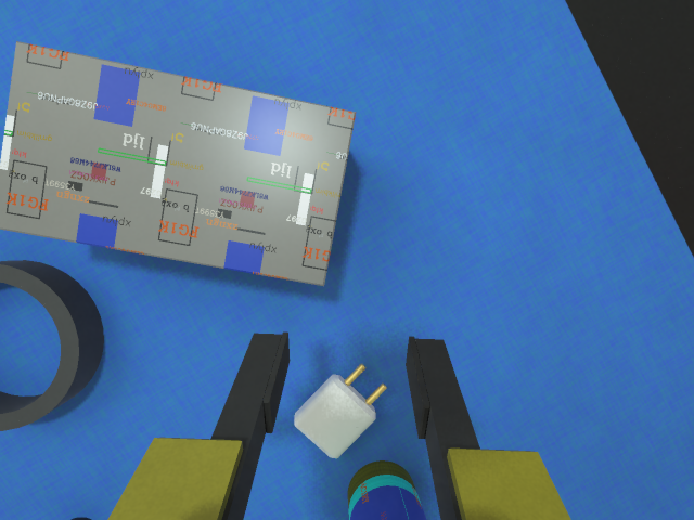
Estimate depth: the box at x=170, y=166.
16.6 centimeters.

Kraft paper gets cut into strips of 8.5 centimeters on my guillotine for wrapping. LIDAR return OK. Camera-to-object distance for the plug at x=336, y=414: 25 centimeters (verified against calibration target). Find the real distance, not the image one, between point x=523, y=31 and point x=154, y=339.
32.7 centimeters.

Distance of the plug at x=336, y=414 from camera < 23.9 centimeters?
No.

